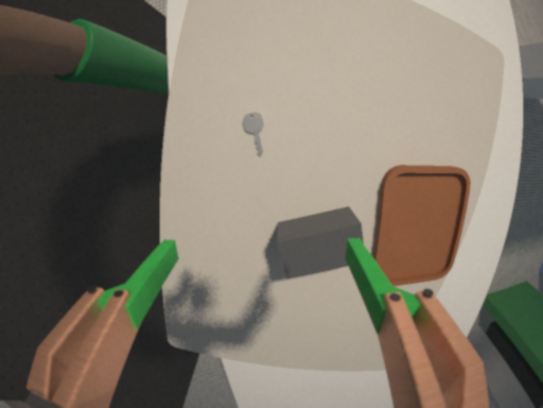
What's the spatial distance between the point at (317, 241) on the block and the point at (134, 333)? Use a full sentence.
The vector from the point at (317, 241) on the block to the point at (134, 333) has a length of 20 cm.
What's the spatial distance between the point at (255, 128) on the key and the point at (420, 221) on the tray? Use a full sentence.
The Euclidean distance from the point at (255, 128) on the key to the point at (420, 221) on the tray measures 24 cm.
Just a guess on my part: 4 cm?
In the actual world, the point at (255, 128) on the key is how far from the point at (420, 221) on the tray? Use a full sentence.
As the crow flies, the point at (255, 128) on the key to the point at (420, 221) on the tray is 24 cm.
